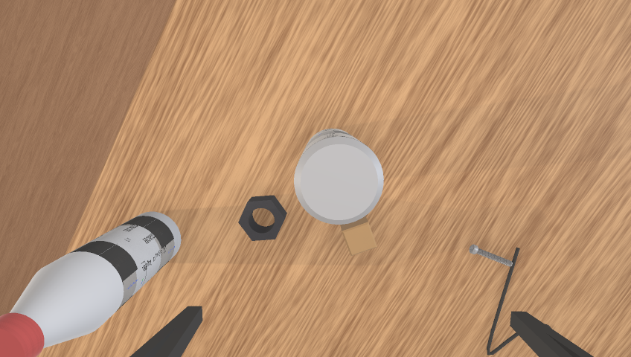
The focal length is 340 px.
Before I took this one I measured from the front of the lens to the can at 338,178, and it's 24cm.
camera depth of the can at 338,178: 24cm
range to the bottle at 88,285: 26.7cm
